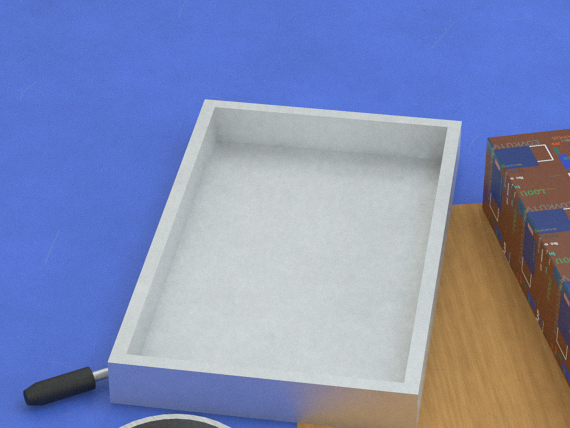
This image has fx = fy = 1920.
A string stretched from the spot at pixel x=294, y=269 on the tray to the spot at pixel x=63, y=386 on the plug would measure 16.1 centimetres.
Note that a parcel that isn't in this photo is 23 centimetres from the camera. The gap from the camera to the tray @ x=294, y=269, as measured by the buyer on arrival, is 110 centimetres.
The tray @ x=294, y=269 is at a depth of 110 centimetres.
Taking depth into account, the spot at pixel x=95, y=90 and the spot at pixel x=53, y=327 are 25 centimetres apart.
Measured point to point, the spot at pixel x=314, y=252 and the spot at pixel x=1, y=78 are 28.9 centimetres apart.
